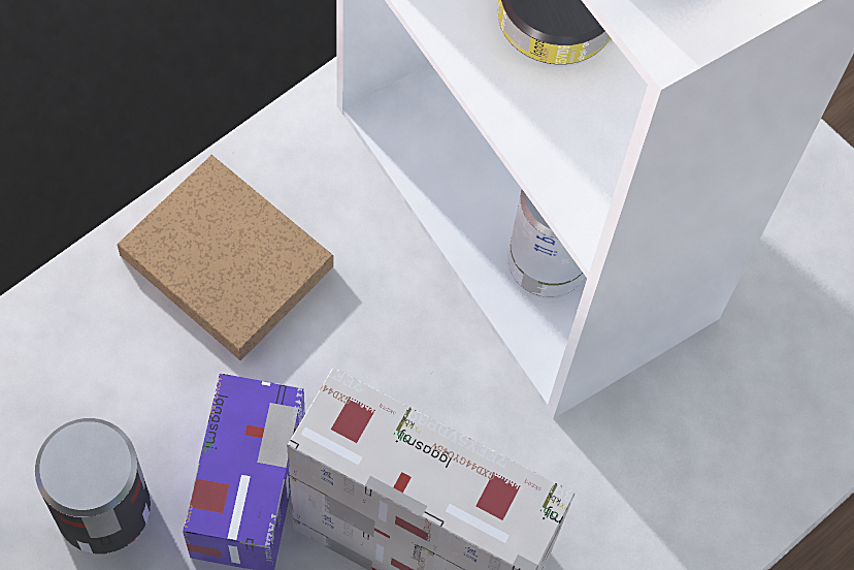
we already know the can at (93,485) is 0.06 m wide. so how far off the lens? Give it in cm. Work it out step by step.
Real size = 6.0 cm, as given
Endpoints: (48, 508), (138, 463)
Size in the image = √((138 - 48)² + (508 - 463)²) = 101 px
Focal length ≈ 1770 px
Distance from the camera = focal length · real size / size in the image = 1770 · 6.0 / 101 = 105.1 cm
